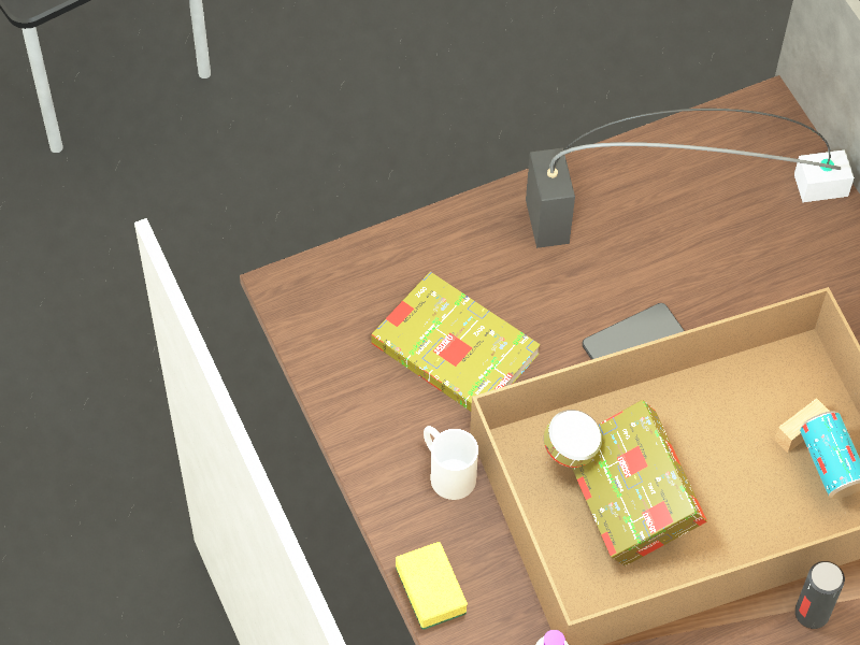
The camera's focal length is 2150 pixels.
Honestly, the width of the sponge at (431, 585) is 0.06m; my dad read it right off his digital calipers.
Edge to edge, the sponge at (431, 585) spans 0.06m.
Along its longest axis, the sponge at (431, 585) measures 0.09m.
